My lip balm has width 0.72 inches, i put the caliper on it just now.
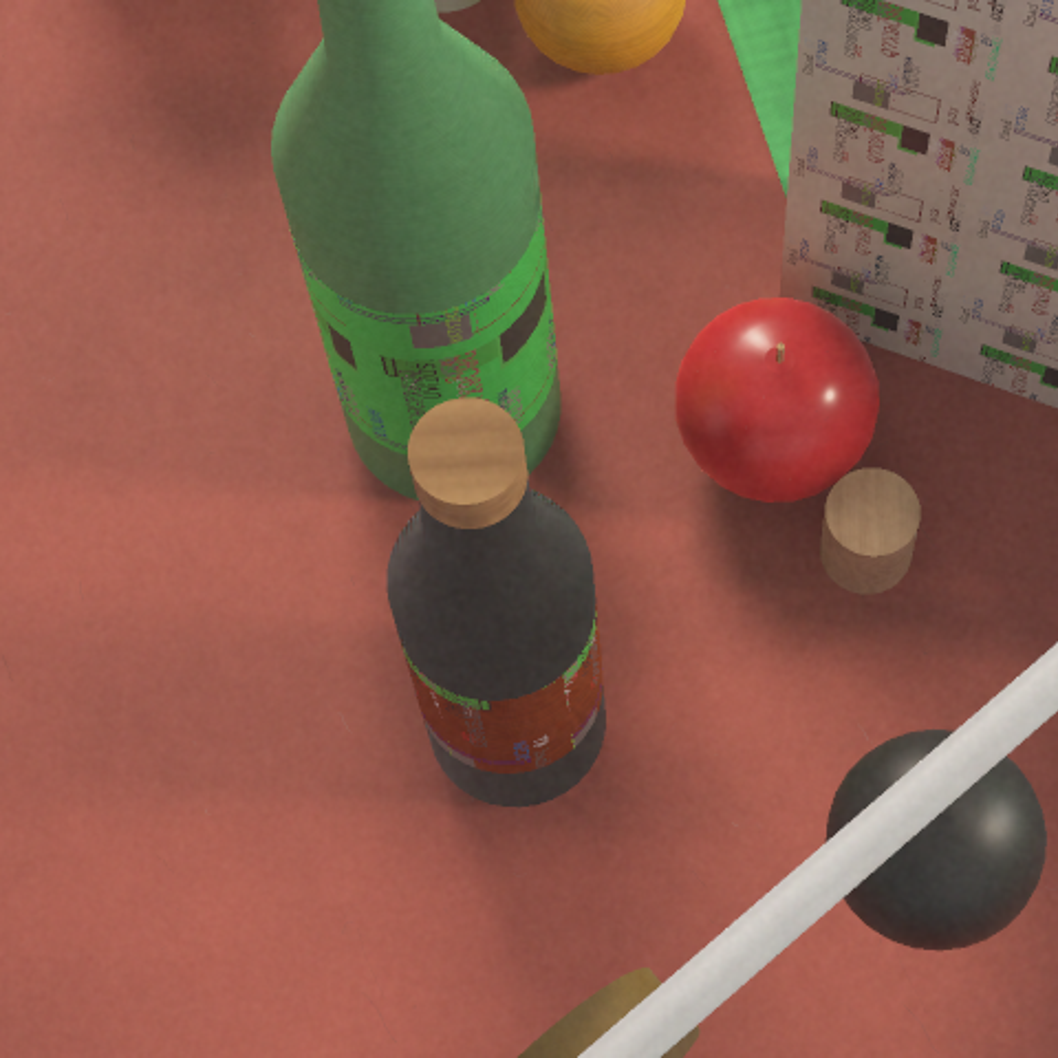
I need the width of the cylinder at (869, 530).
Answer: 1.2 inches wide.
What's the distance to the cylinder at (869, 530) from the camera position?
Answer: Maybe 35.1 inches.
